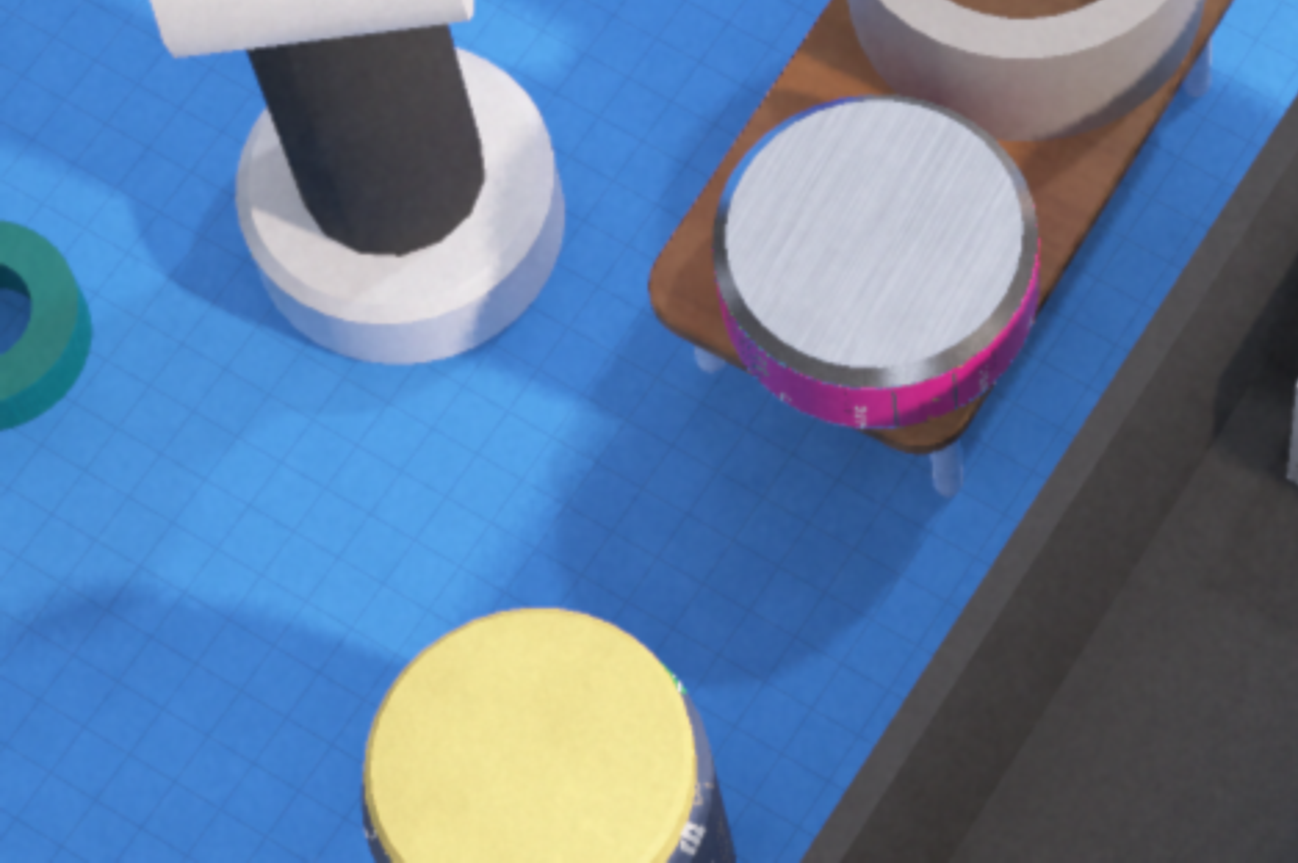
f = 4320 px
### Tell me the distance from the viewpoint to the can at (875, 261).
44.1 inches

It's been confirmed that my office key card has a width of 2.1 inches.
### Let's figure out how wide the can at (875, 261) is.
3.3 inches

